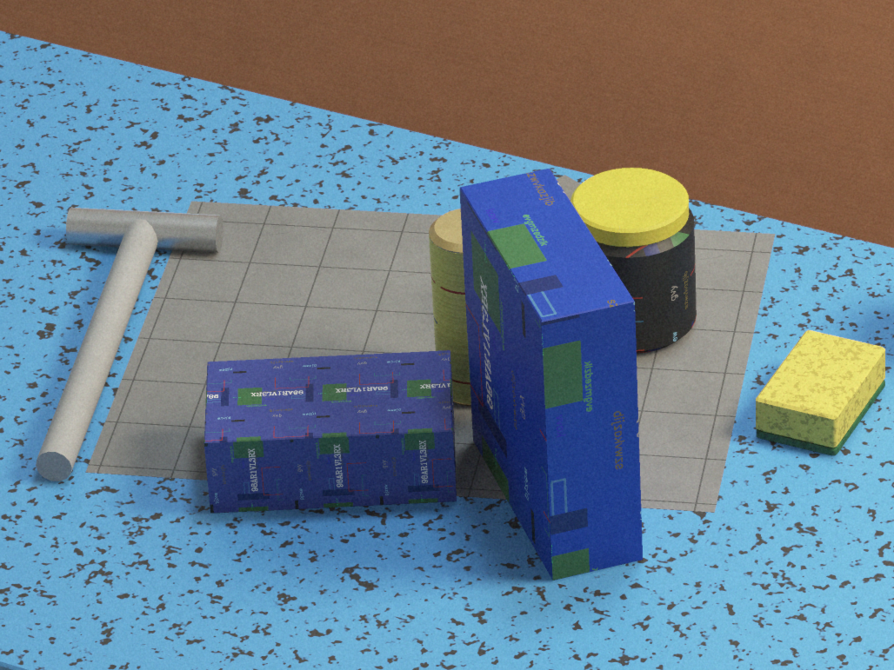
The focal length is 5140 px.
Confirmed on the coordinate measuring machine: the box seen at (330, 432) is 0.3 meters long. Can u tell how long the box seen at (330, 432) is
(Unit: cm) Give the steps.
Real size = 30.0 cm, as given
There's nothing to calculate: the length is 30.0 cm.
